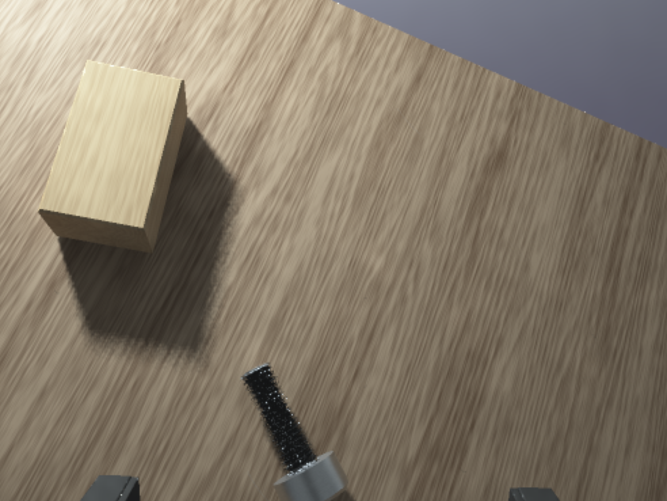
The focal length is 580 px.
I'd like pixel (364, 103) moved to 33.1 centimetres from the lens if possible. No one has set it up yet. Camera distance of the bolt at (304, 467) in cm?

31.2 centimeters or so.

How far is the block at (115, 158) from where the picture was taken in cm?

Approximately 33.4 centimeters.

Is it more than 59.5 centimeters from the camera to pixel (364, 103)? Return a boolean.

false

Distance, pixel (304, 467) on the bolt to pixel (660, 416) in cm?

Somewhere around 24.4 centimeters.

